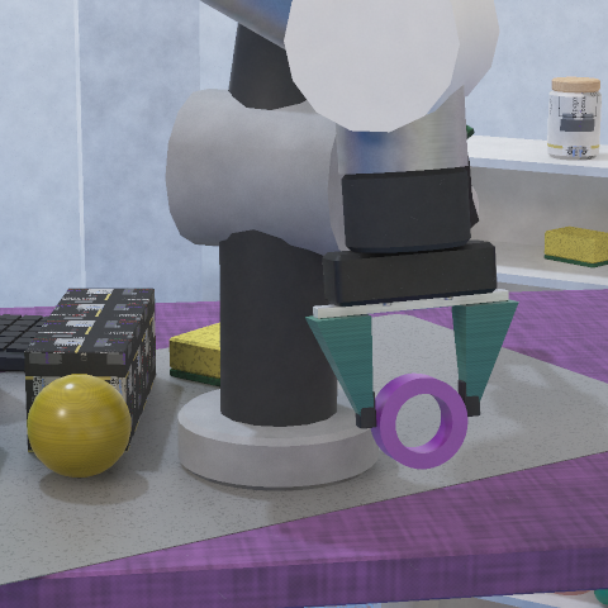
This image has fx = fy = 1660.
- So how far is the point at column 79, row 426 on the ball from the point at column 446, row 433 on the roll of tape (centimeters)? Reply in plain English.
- Approximately 26 centimetres.
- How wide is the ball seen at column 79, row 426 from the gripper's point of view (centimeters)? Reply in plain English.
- Just about 6 centimetres.
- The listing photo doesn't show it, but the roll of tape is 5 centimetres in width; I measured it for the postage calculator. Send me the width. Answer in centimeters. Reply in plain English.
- The answer is 5 centimetres.
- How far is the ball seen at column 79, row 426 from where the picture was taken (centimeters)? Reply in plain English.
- The depth is 104 centimetres.
